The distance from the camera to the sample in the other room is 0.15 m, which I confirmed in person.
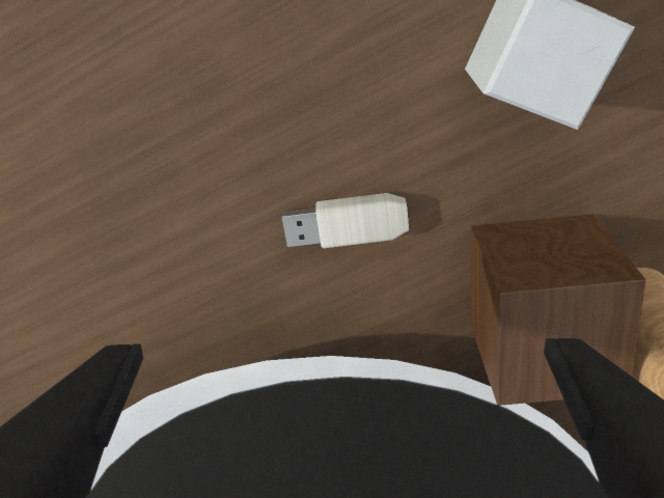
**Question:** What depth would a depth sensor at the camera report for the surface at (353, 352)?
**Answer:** 0.26 m

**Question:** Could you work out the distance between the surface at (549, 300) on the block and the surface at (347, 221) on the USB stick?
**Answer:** 0.07 m

